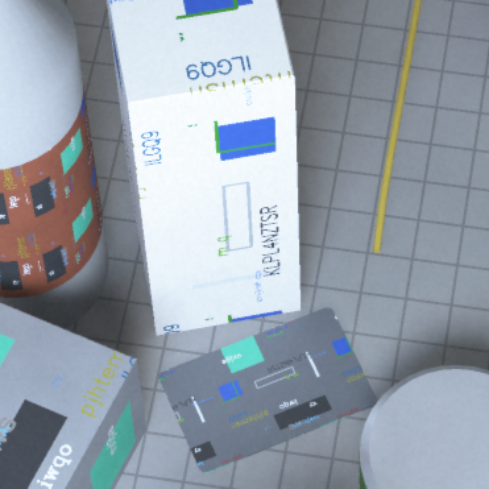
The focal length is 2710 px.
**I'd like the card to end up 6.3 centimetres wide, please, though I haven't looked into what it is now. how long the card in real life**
Approx. 8.5 centimetres.

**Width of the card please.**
Approx. 5.2 centimetres.

